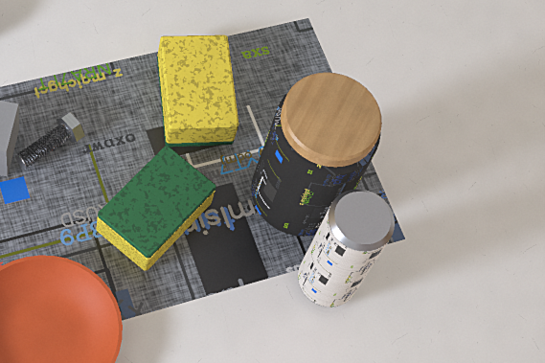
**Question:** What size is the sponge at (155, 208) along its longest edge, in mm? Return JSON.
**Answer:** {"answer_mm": 95}

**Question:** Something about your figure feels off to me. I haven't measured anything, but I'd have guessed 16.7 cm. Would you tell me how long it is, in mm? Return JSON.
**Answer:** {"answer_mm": 95}

